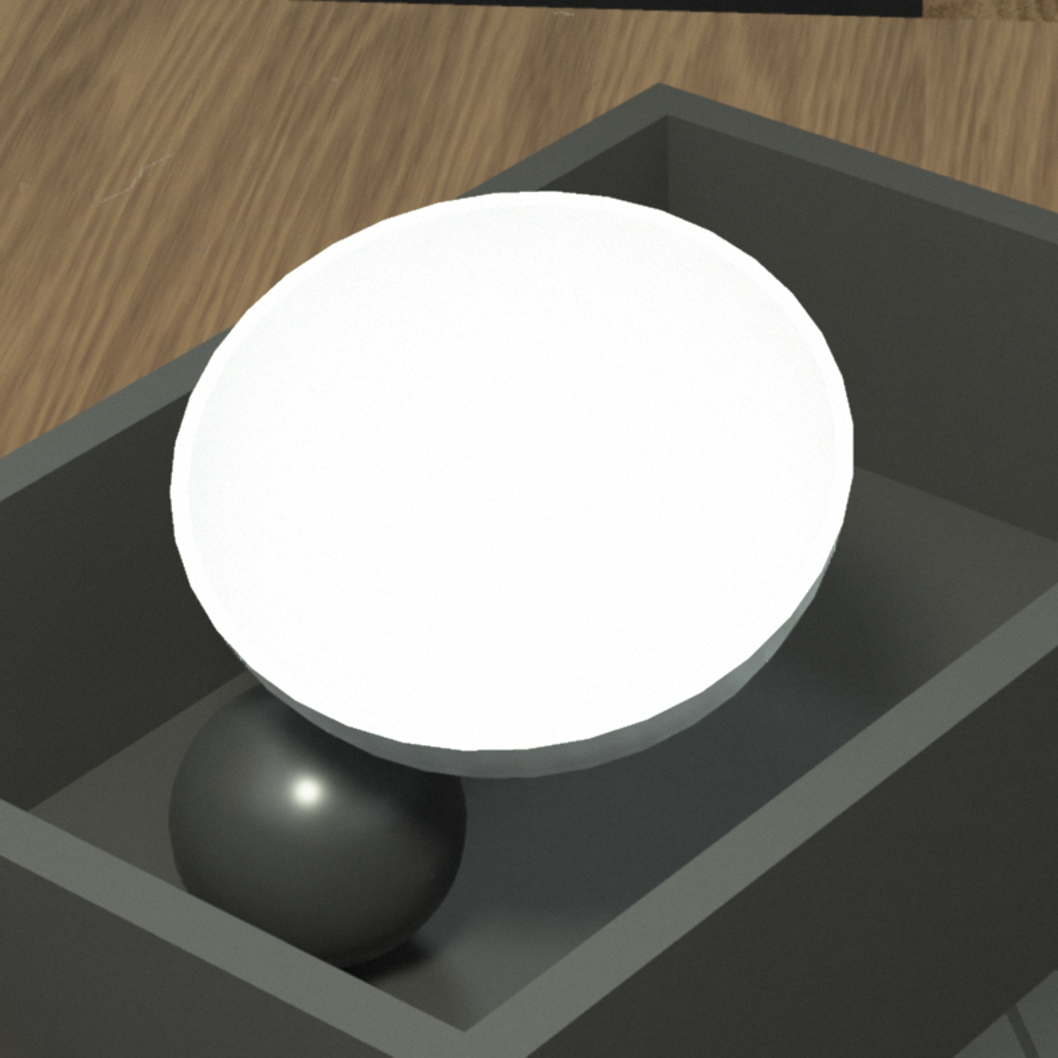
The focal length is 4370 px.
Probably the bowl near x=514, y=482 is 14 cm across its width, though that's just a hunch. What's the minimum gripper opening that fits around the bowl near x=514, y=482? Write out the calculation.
Distance ≈ 78.5 cm
Opposite edges: (172, 485), (849, 485)
Span in pixels = 849 - 172 = 677 px
Actual span = distance * span in pixels / focal length = 78.5 * 677 / 4370 = 12.2 cm
